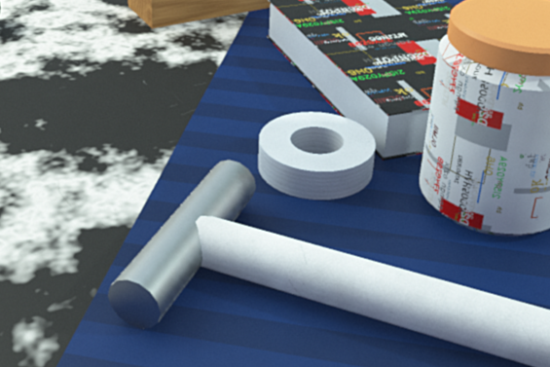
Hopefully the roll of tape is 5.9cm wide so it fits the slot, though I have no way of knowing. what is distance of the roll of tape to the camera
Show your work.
True span ≈ 6.5 cm
Endpoints: (259, 153), (373, 158)
Apparent span = √((373 − 259)² + (158 − 153)²) = 114 px
Focal length ≈ 820 px
Distance = focal length × true span / apparent span = 820 × 6.5 / 114 = 46.8 cm
